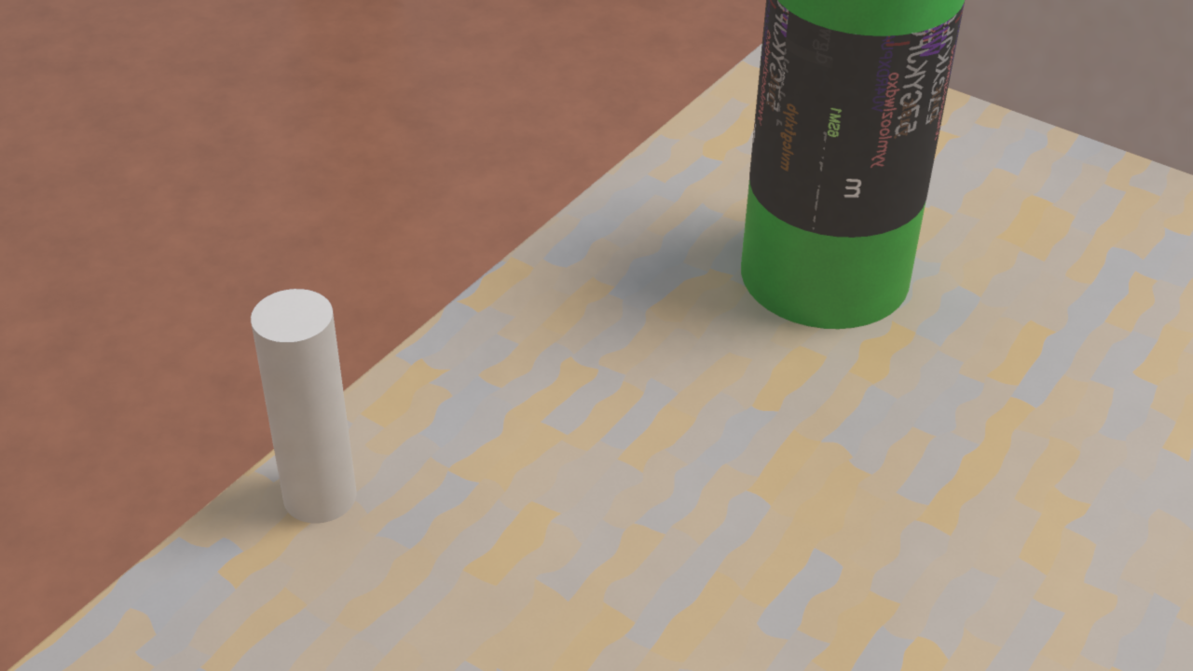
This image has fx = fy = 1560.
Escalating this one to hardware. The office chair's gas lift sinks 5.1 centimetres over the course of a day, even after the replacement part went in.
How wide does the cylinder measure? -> ~2.1 centimetres.
